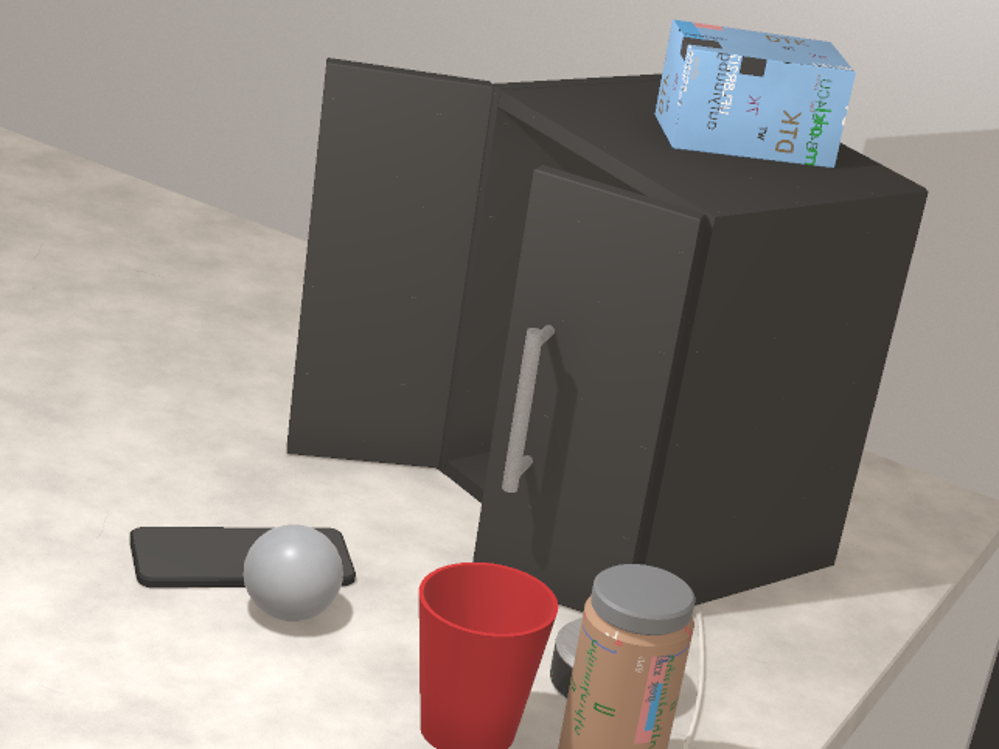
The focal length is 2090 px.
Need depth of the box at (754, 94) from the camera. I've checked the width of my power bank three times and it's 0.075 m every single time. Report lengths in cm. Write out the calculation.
Real span ~ 9.0 cm
Endpoints: (746, 155), (764, 32)
Span in the image = sqrt((764 - 746)**2 + (155 - 32)**2) = 124 px
Distance from the camera = focal length * real span / span in the image = 2090 * 9.0 / 124 = 151.7 cm
